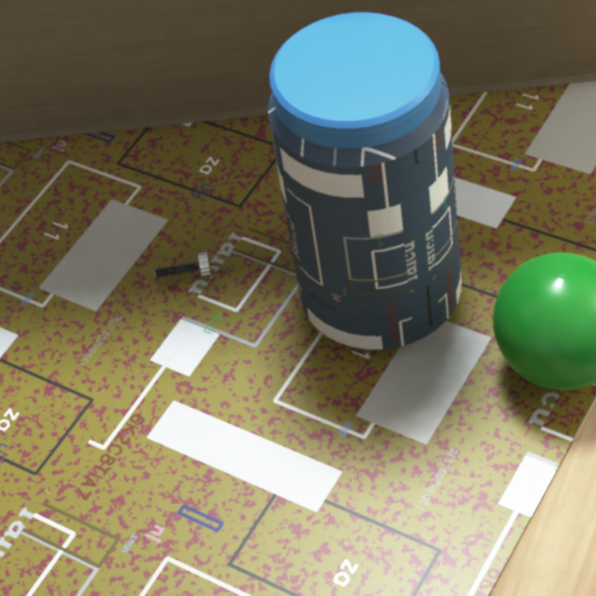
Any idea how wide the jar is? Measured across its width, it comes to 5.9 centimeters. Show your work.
Actual size ~ 5.9 cm (your figure)
Answer: 5.9 cm
